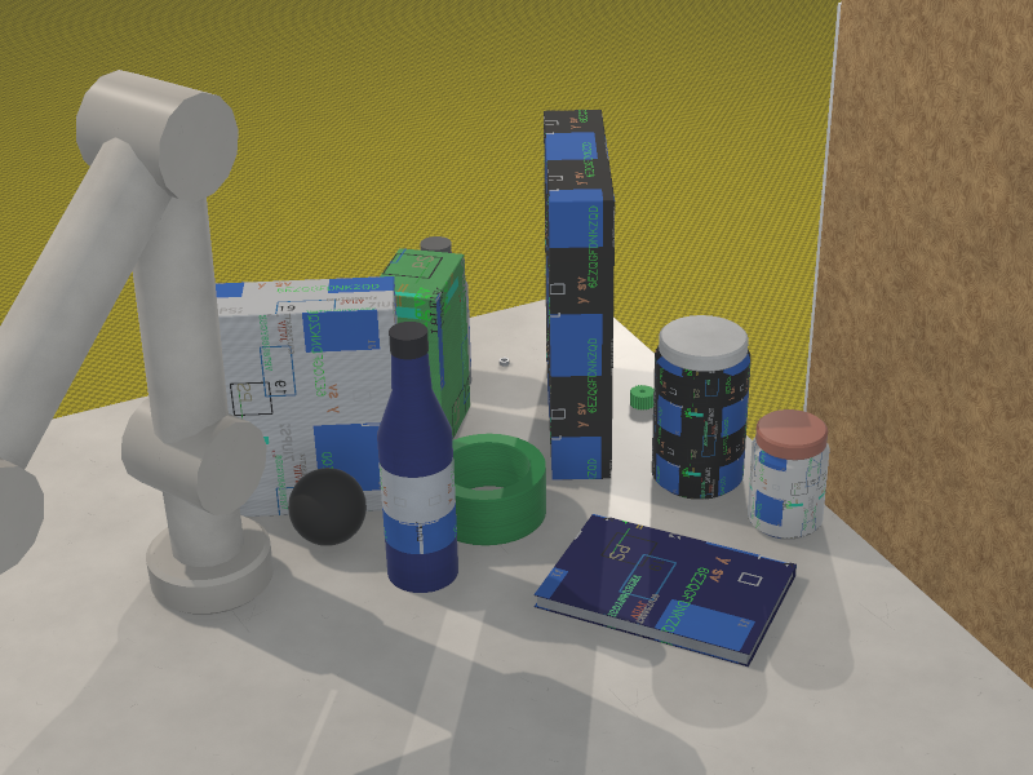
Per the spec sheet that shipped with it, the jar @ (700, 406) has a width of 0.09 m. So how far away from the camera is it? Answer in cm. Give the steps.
True size ≈ 9.0 cm, as given
Edges: (654, 405), (747, 409)
Size in pixels = √((747 − 654)² + (409 − 405)²) = 93 px
Focal length ≈ 1620 px
Depth = focal length × true size / size in pixels = 1620 × 9.0 / 93 = 156.8 cm
